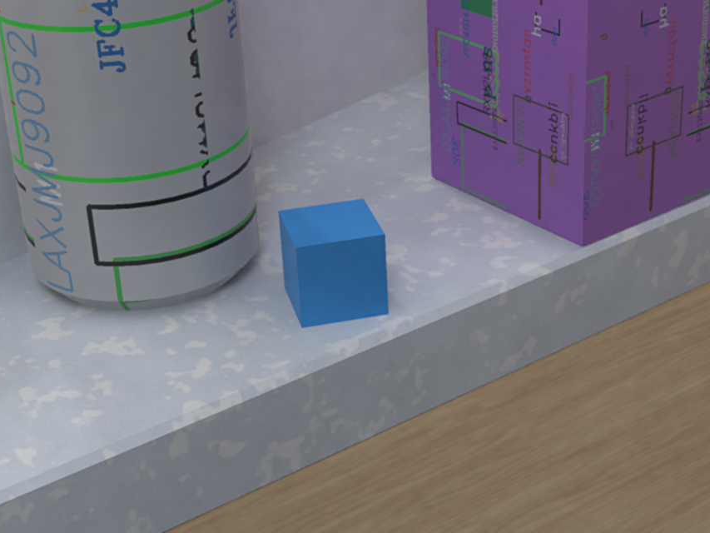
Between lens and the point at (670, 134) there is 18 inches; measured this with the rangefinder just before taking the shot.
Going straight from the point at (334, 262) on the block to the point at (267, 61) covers 6 inches.
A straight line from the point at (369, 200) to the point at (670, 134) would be 4 inches long.
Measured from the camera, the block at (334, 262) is 16 inches away.
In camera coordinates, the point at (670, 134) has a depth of 18 inches.
